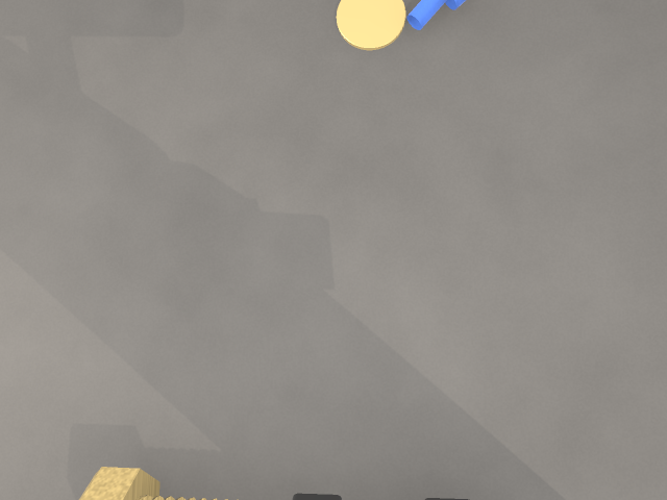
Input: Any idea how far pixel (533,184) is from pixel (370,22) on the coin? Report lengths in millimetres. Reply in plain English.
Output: Roughly 80 mm.
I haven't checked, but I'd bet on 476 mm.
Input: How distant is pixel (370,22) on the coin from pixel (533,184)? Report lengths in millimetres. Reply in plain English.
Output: ~80 mm
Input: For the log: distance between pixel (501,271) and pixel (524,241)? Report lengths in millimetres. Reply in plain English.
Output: It comes to 13 mm.
